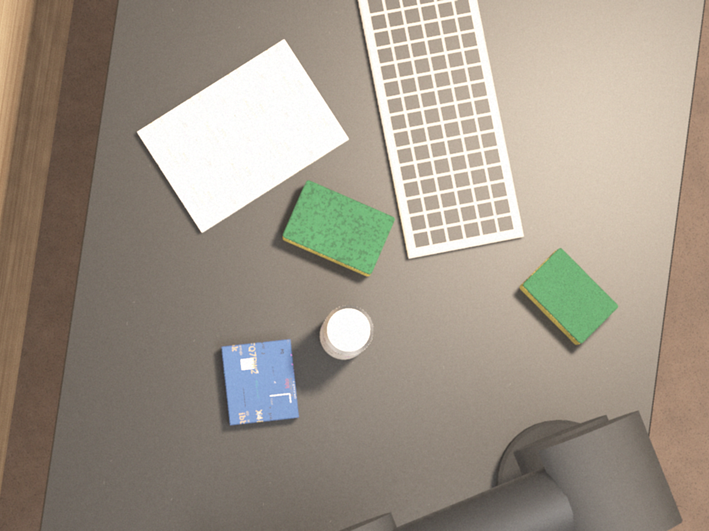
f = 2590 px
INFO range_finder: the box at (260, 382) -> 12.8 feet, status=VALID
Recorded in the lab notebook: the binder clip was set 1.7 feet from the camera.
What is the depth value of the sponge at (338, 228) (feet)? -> 12.8
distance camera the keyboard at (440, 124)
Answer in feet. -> 13
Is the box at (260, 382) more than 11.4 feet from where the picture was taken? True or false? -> true
